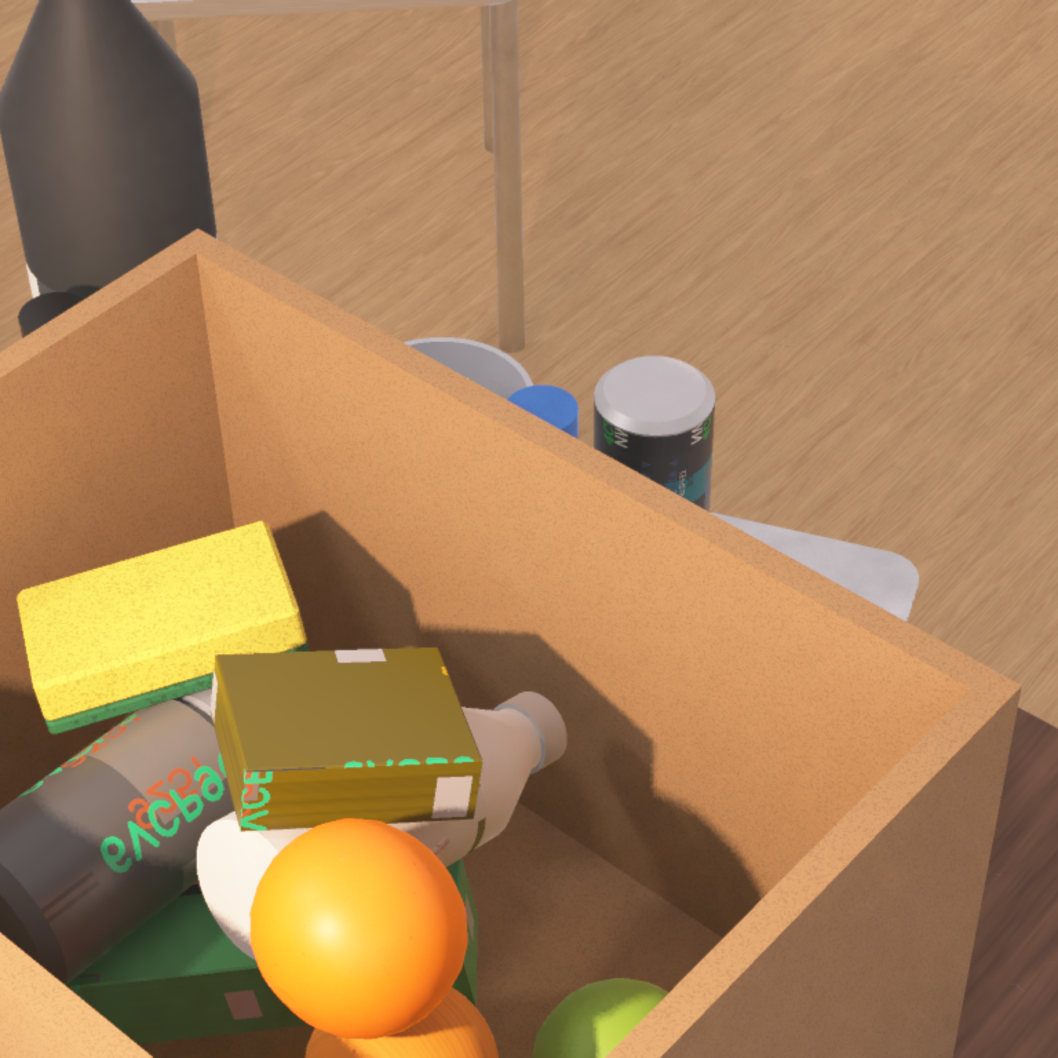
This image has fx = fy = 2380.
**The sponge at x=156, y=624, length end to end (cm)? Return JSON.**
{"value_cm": 10.3}

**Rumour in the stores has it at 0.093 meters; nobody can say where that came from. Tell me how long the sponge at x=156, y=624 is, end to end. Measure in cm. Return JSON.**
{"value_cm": 10.3}

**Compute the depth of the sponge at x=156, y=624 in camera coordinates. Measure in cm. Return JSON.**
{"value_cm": 91.4}

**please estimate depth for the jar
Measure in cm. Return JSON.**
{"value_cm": 86.6}

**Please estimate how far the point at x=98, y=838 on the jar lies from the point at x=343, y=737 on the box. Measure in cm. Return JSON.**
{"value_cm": 10.8}

